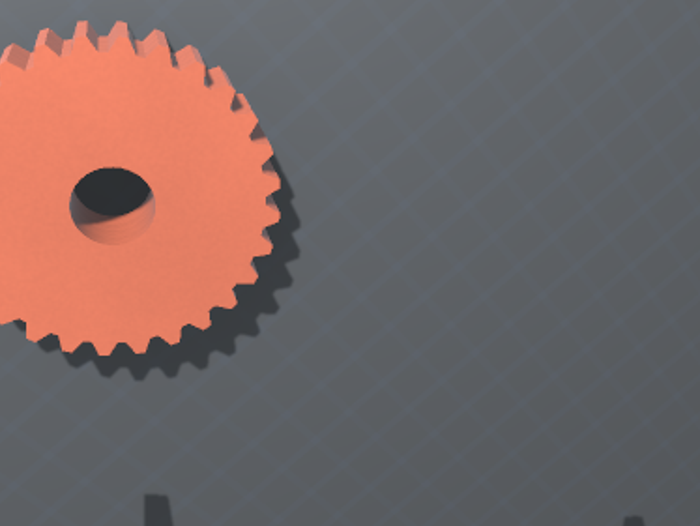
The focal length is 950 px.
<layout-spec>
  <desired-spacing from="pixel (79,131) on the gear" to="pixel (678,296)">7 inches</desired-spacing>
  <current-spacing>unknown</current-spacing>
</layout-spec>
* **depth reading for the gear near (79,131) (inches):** 6
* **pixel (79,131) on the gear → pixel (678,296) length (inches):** 5
